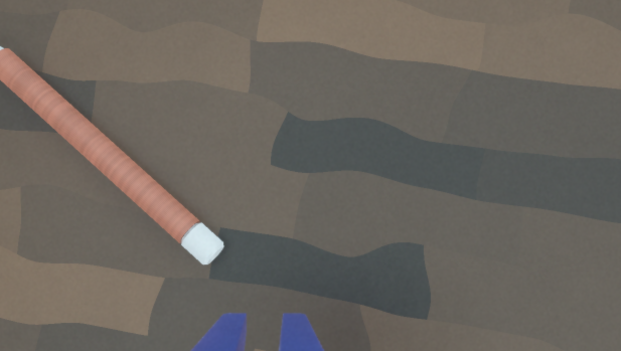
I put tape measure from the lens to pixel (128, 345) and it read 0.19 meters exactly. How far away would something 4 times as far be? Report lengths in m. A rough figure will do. 0.76 meters.
